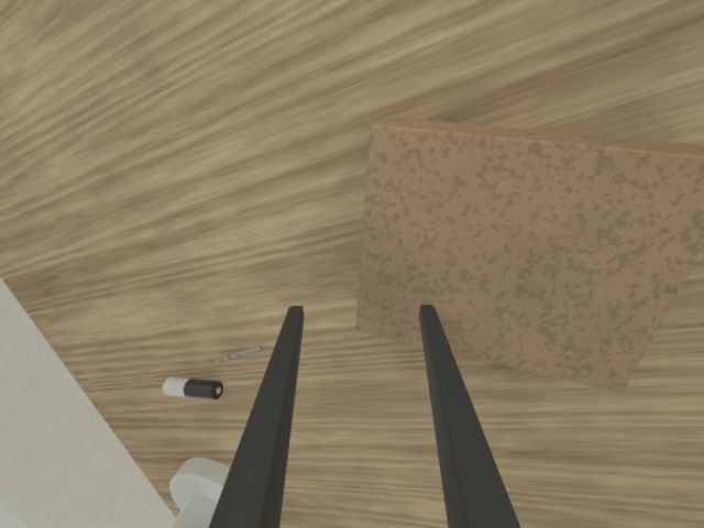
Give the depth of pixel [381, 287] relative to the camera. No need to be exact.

17 centimeters

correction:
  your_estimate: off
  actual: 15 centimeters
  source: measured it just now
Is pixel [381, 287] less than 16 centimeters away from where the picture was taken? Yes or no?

Yes

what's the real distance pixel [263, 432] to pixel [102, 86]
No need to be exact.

19 centimeters

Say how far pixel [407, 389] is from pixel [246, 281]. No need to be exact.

11 centimeters

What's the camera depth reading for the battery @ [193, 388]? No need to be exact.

25 centimeters

